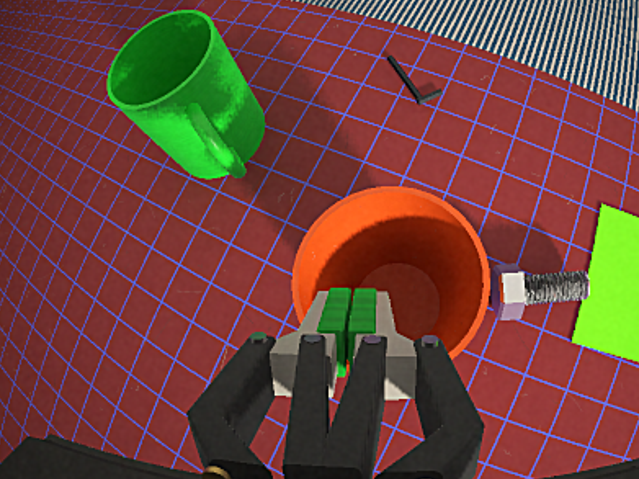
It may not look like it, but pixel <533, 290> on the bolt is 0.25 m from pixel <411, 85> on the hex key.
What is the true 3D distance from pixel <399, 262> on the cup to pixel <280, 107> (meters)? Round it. 0.22 m
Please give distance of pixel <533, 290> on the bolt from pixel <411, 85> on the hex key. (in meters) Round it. 0.25 m
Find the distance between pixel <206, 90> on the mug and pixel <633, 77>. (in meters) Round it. 1.89 m
